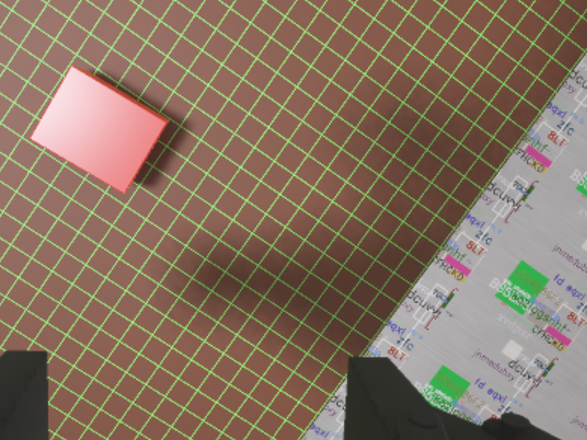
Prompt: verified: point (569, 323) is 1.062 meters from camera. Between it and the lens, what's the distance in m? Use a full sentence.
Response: Relative to the camera, point (569, 323) sits at a depth of 1.062 meters.

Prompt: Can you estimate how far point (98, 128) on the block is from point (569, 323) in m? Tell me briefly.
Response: Straight-line distance, point (98, 128) on the block to point (569, 323): 0.995 meters.

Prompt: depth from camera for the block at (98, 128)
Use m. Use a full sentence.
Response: The block at (98, 128) has a depth from the camera of 0.23 meters.

